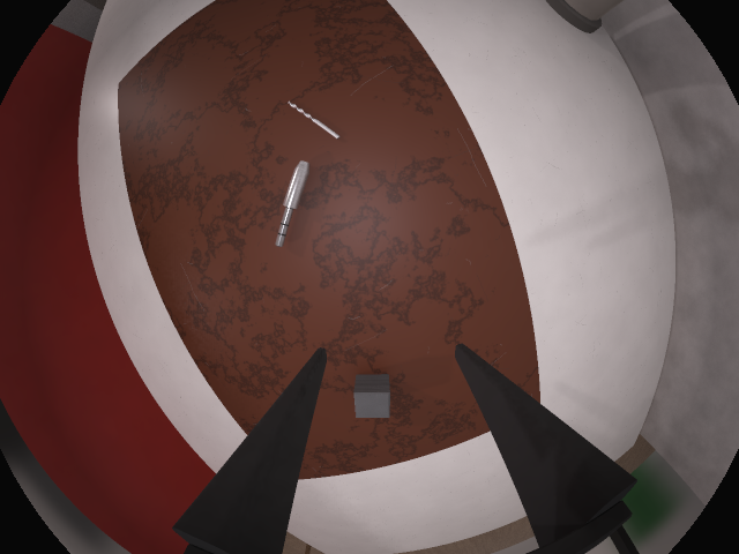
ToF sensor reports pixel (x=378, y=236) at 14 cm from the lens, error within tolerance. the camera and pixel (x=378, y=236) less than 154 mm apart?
yes
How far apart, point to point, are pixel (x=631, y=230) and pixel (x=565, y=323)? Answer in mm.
approx. 109 mm
